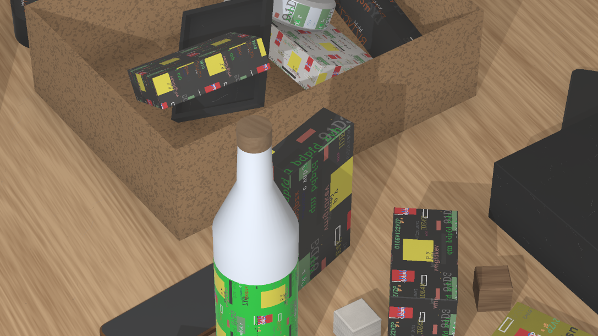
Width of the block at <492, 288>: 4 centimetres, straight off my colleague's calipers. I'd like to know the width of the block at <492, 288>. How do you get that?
Actual size = 4.0 cm (from the question)
No estimate is needed, so the answer is 4.0 cm.
